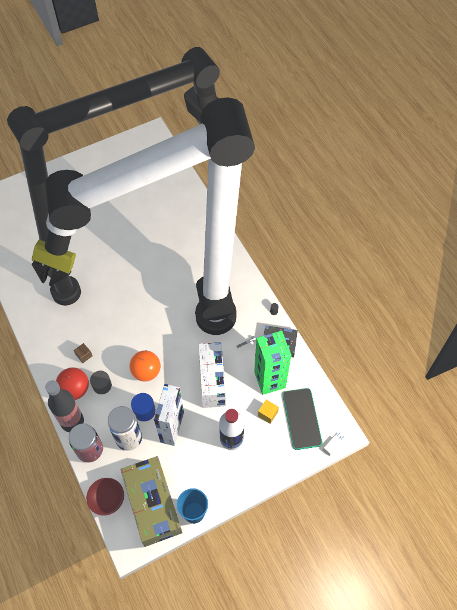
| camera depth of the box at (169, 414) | 1.65 m |
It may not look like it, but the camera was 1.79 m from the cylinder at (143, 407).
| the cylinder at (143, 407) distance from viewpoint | 1.79 m |
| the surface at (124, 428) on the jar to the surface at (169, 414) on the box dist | 0.11 m |
